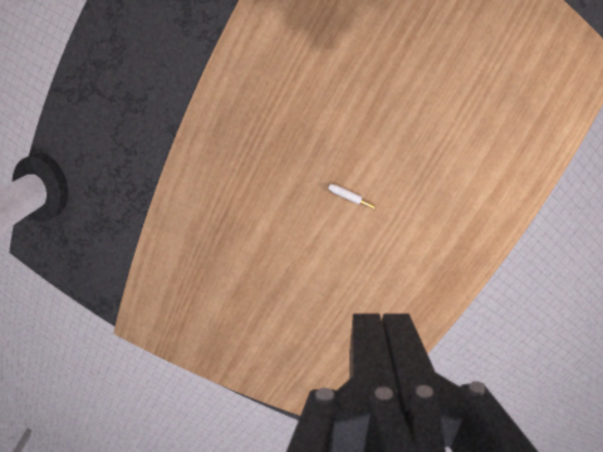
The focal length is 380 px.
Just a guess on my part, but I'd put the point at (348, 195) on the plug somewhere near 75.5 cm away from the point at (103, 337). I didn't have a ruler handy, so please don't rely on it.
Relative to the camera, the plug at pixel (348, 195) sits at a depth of 40.6 cm.
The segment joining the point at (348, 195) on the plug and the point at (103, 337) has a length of 176.3 cm.
